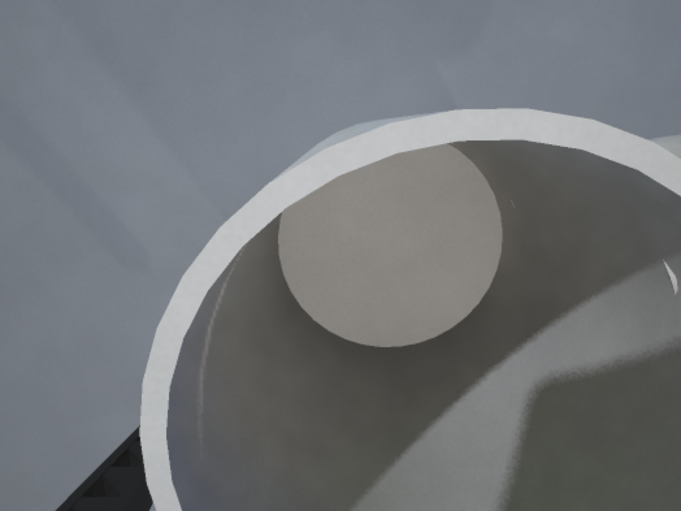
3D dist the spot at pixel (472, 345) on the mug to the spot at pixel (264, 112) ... 4 inches
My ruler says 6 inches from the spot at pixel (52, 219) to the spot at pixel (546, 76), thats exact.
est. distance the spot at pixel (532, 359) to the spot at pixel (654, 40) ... 4 inches
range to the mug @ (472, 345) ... 5 inches
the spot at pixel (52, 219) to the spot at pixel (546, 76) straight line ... 6 inches
